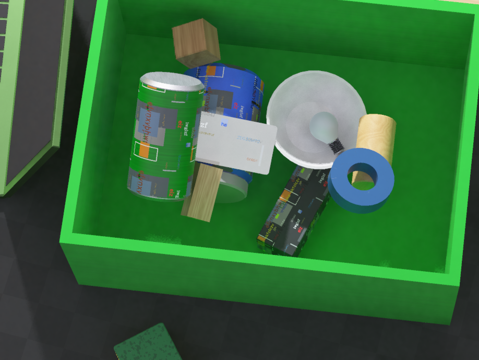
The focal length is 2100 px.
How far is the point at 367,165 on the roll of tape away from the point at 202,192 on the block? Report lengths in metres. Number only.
0.17
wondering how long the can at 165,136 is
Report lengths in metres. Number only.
0.13
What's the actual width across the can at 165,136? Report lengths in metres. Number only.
0.06
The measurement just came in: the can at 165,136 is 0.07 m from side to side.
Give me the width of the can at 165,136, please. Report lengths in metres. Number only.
0.07
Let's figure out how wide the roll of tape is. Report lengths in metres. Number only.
0.07
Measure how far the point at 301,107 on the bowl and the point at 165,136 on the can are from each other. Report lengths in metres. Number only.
0.21
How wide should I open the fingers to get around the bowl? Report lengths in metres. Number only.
0.11
